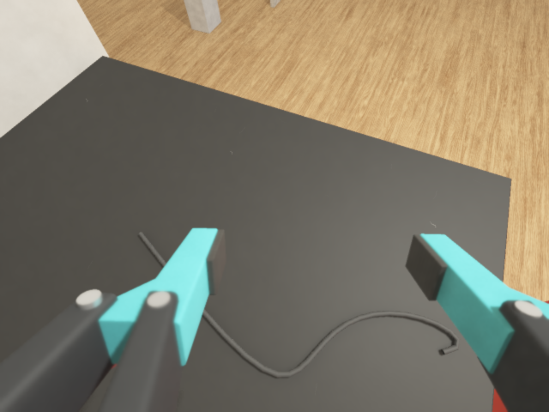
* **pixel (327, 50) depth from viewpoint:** 214.1 cm.
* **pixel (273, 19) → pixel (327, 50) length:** 62.9 cm.
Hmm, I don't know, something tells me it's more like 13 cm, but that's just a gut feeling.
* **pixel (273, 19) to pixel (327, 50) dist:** 62.9 cm.
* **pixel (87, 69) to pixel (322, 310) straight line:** 63.6 cm.
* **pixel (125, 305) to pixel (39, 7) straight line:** 64 cm.
